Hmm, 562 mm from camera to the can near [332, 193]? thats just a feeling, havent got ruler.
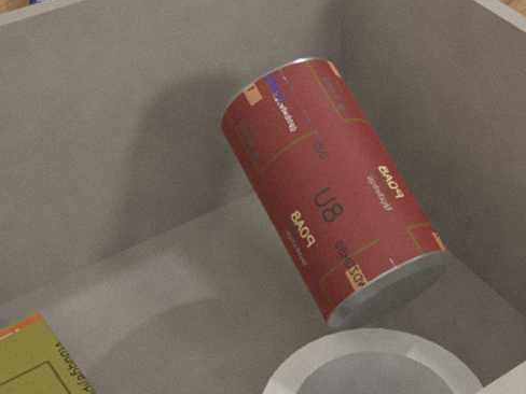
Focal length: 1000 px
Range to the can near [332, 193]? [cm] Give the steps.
True size ~ 6.4 cm
Edge pixels: (272, 221), (390, 157)
Size in pixels = sqrt((390 - 272)**2 + (221 - 157)**2) = 134 px
Distance from the camera = focal length * true size / size in pixels = 1000 * 6.4 / 134 = 47.8 cm
